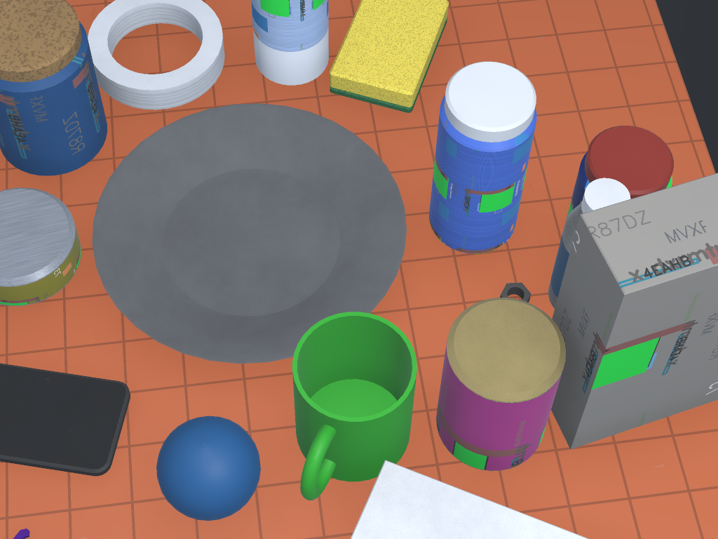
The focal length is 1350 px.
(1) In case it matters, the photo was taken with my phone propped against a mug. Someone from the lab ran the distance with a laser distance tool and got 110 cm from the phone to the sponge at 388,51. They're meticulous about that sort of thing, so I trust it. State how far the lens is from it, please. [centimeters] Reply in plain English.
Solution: 110 cm from the camera.
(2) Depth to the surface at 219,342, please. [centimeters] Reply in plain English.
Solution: 96.2 cm from the camera.
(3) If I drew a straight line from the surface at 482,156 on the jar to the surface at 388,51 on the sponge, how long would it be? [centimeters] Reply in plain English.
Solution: Straight line: 21.8 cm.
